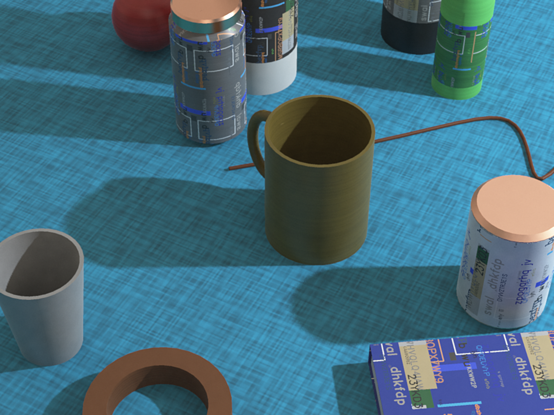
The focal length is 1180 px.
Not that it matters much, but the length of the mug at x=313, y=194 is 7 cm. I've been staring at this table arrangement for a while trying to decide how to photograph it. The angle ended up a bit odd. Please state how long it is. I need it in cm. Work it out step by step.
Physical size = 7.0 cm (as stated)
So the length is 7.0 cm.
